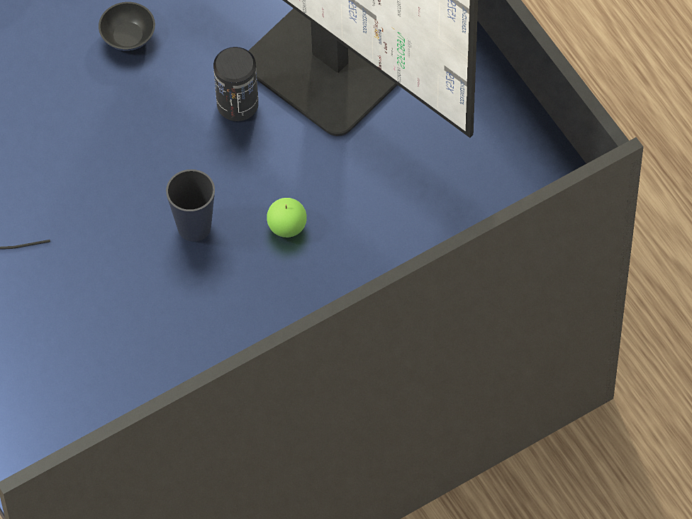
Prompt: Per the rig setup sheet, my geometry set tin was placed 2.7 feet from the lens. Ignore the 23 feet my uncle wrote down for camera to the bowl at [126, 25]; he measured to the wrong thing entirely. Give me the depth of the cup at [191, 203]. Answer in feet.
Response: roughly 17.2 feet

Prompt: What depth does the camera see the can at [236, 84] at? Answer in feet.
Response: roughly 17.2 feet

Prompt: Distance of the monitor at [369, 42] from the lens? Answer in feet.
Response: roughly 17.1 feet

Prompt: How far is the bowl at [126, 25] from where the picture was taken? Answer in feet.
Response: roughly 17.8 feet

